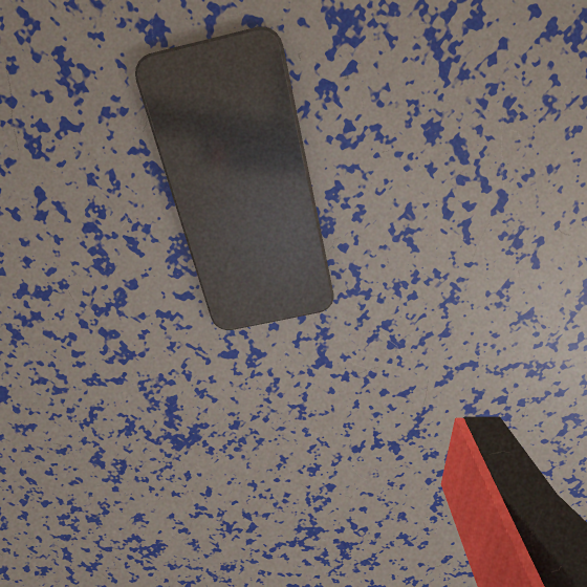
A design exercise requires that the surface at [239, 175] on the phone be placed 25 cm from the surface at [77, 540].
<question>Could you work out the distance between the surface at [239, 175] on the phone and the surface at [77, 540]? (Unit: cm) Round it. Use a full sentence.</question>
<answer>A string stretched from the surface at [239, 175] on the phone to the surface at [77, 540] would measure 30 cm.</answer>
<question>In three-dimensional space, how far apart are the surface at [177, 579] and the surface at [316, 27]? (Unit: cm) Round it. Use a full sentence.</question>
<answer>The 3D distance between the surface at [177, 579] and the surface at [316, 27] comes to 39 cm.</answer>
